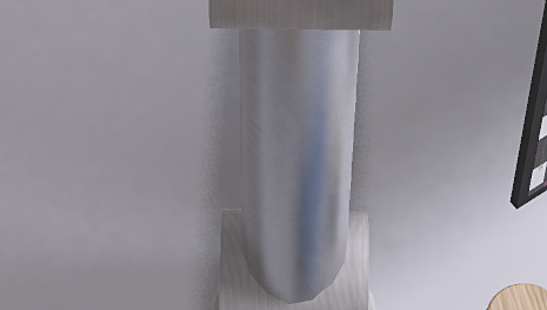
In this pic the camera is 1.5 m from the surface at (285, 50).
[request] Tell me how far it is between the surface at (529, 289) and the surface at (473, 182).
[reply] It comes to 0.19 m.
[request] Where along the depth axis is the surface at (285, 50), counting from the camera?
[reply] The stated value is 1.5 m.
